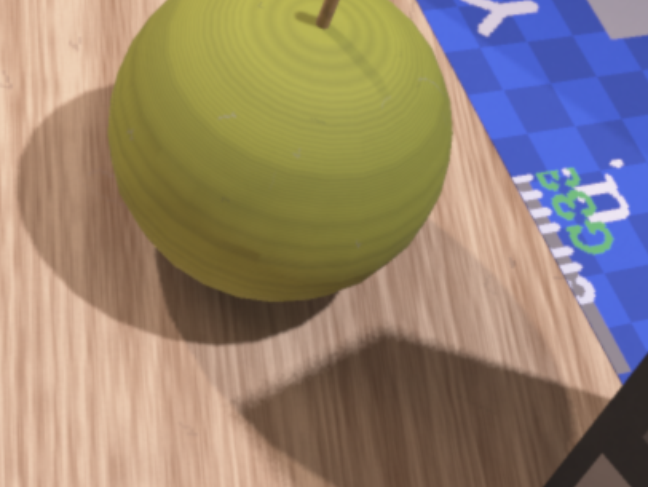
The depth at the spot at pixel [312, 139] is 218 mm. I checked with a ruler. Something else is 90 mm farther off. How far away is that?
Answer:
Going by the figure you gave, it's 308 mm.
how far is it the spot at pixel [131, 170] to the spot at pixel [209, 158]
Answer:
The direct distance between the spot at pixel [131, 170] and the spot at pixel [209, 158] works out to 14 mm.
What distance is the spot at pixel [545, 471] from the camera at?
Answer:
The distance from the camera to the spot at pixel [545, 471] is 246 mm.
